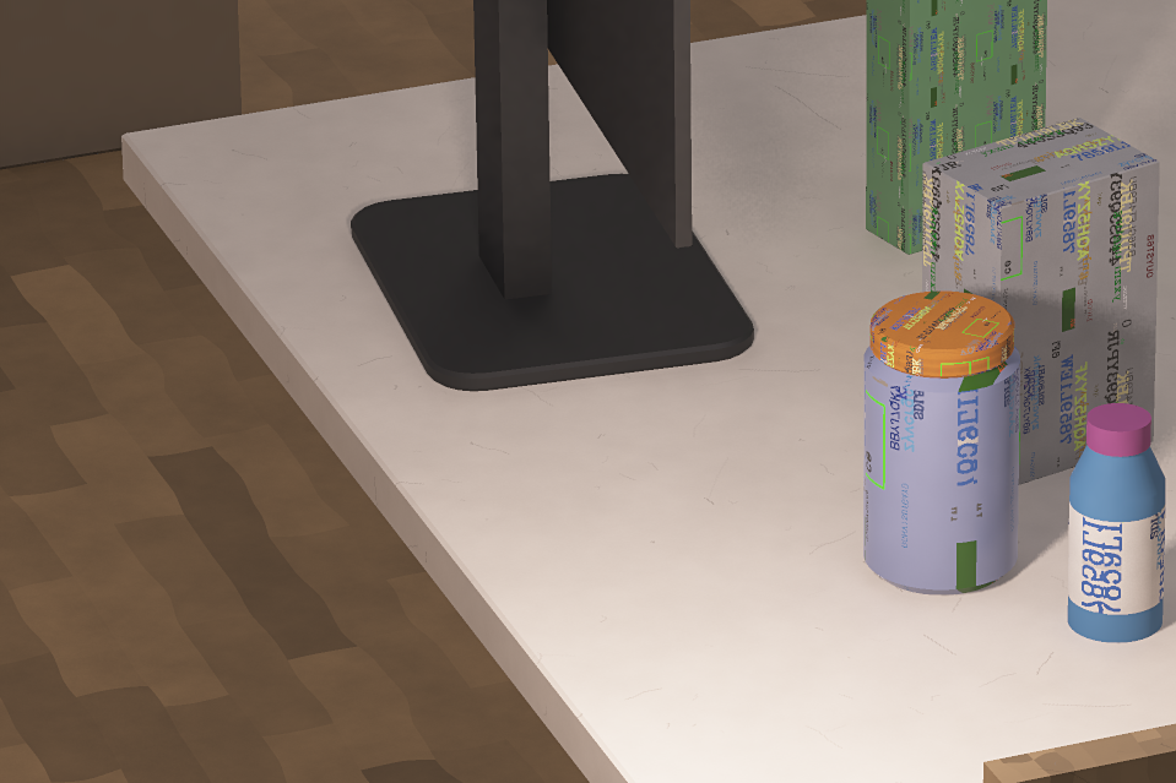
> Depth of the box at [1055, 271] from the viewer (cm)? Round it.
352 centimeters
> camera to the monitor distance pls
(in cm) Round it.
352 centimeters
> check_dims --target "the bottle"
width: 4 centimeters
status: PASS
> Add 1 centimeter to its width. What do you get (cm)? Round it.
5 centimeters
